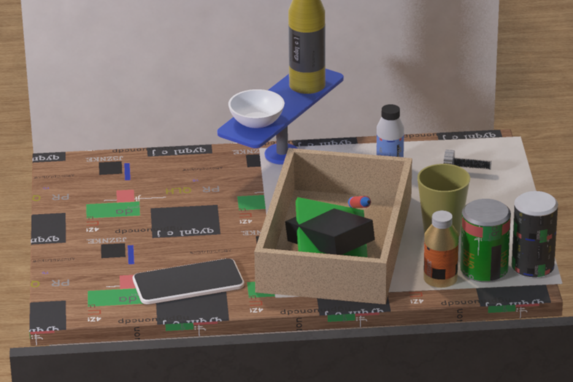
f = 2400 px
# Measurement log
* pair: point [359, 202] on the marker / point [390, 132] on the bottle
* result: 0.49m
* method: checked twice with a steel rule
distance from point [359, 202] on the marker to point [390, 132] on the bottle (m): 0.49
